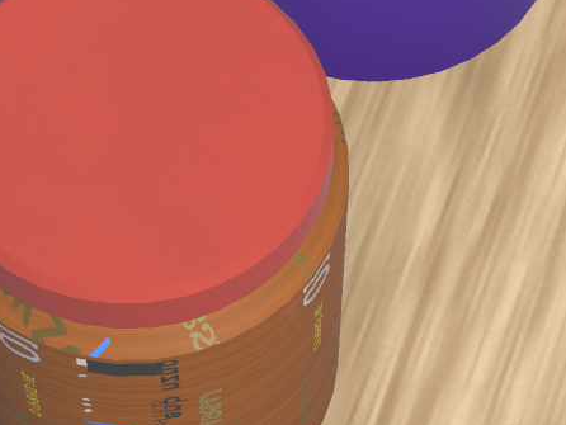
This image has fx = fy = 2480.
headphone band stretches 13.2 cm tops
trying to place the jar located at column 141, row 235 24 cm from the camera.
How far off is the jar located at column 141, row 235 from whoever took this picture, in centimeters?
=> 48.3
